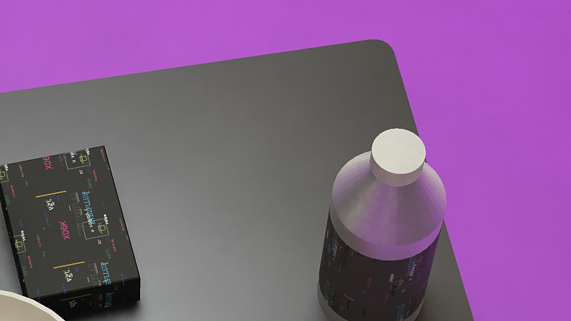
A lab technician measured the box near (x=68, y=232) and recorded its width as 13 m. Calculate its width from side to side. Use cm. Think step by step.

13 m can't be right, so I'll go by the picture.
Depth ≈ 132.8 cm
Opposite edges: (11, 246), (124, 219)
Size in pixels = √((124 - 11)² + (246 - 219)²) = 116 px
Focal length ≈ 2180 px
True size = depth × size in pixels / focal length = 132.8 × 116 / 2180 = 7.1 cm
